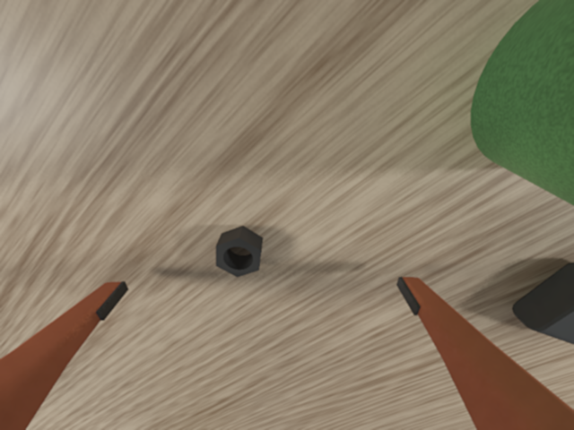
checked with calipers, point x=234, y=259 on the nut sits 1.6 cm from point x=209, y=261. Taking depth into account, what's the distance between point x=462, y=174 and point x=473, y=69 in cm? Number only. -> 3.9
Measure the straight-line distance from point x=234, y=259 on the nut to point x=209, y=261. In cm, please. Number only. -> 1.6
